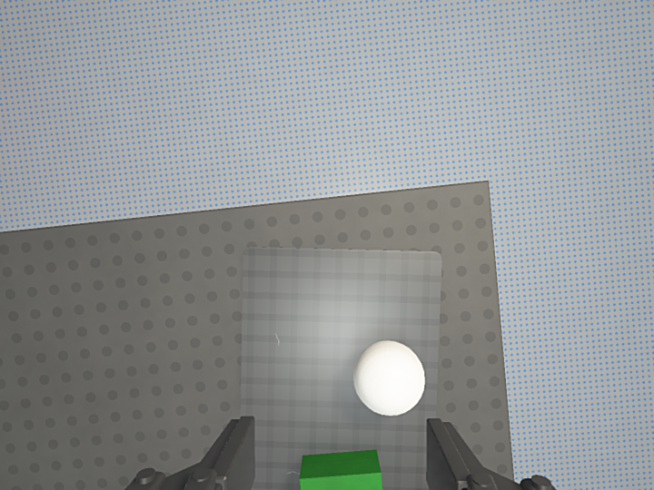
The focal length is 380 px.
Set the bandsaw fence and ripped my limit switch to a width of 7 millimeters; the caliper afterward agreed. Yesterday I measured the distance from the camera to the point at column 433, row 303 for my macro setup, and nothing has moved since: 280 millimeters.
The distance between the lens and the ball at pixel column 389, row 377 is 236 millimeters.
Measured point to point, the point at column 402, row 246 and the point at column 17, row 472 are 347 millimeters apart.
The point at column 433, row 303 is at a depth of 280 millimeters.
